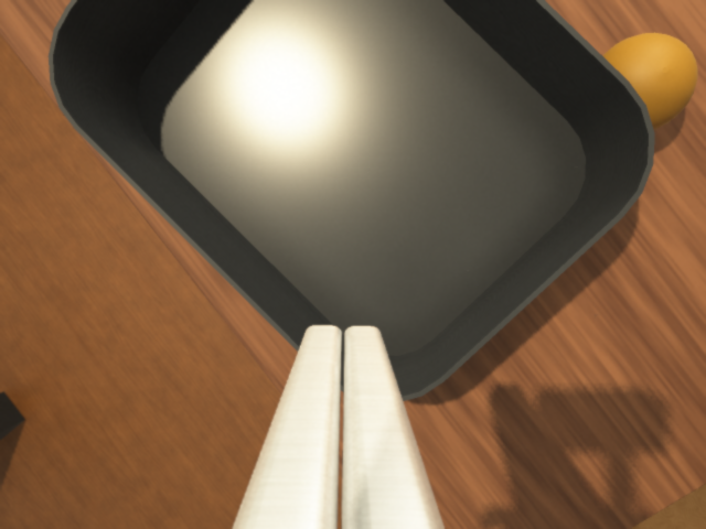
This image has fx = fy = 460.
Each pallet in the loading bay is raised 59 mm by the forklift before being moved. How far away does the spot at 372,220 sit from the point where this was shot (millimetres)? Approximately 329 mm.
